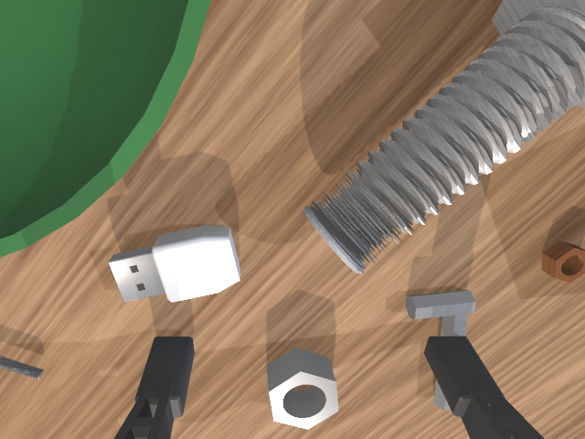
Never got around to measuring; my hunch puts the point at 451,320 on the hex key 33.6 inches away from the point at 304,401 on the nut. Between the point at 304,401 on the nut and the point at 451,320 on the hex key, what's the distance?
2 inches.
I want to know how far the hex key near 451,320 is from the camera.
4.3 inches.
